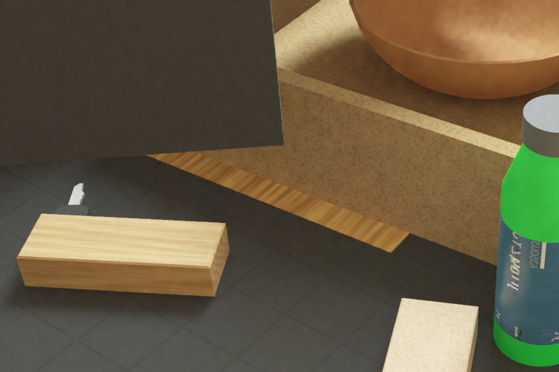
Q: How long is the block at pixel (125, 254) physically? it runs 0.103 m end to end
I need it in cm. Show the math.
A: True span = 10.3 cm (given)
Answer: 10.3 cm
